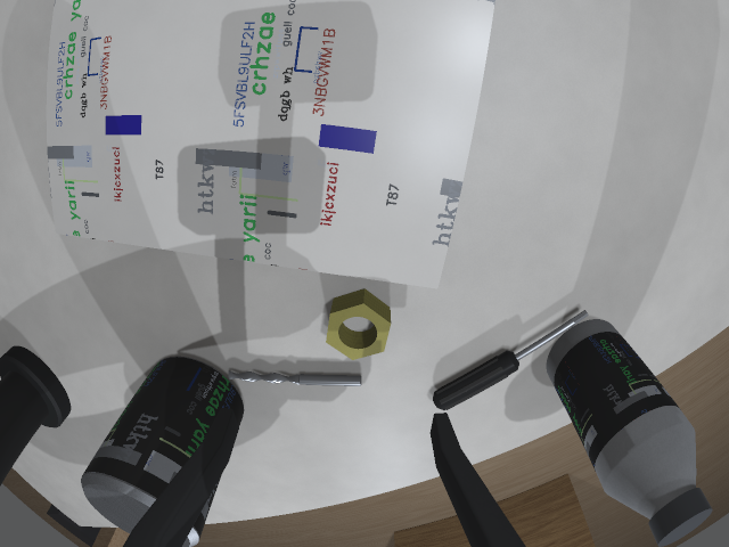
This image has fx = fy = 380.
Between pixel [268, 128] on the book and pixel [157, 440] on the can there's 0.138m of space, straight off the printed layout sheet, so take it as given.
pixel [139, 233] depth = 0.15m
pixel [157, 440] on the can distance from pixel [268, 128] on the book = 0.138m
